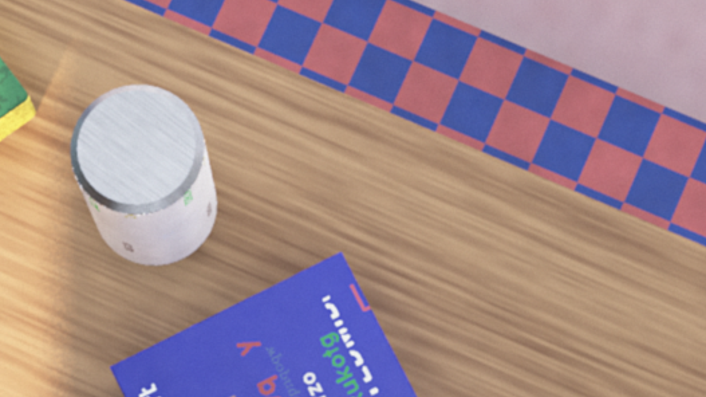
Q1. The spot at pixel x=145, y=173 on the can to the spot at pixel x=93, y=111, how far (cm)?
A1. 4.1 centimeters

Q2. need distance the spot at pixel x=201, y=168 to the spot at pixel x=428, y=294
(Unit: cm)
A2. 16.8 centimeters

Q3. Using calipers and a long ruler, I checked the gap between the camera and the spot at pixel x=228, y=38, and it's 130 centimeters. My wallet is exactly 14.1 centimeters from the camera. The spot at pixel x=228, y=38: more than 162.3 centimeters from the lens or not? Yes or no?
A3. no

